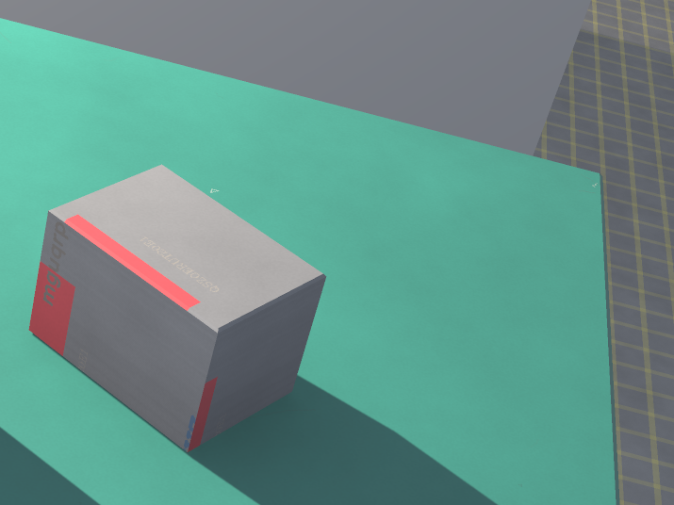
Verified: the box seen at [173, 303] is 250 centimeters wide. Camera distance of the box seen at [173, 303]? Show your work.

250 centimeters can't be right, so I'll go by the picture.
Physical size ≈ 8.6 cm
Endpoints: (46, 221), (293, 388)
Apparent size = sqrt((293 - 46)^2 + (388 - 221)^2) = 298 px
Focal length ≈ 1670 px
Depth = focal length * physical size / apparent size = 1670 * 8.6 / 298 = 48.2 cm
